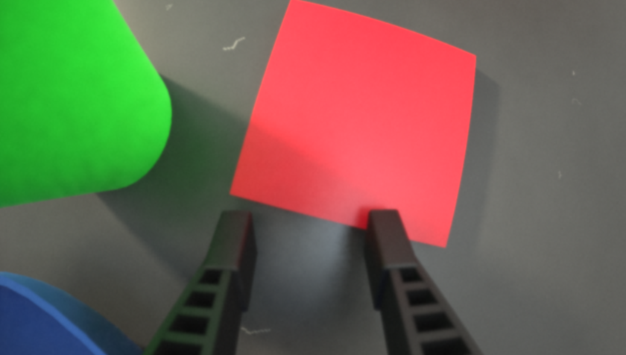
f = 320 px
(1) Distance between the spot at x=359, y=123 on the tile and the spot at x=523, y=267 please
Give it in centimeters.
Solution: 9.2
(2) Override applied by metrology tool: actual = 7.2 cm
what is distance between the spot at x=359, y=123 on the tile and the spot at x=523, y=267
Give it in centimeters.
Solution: 7.2
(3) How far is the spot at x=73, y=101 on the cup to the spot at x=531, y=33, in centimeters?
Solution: 13.9
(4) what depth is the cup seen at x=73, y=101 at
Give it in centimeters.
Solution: 3.6
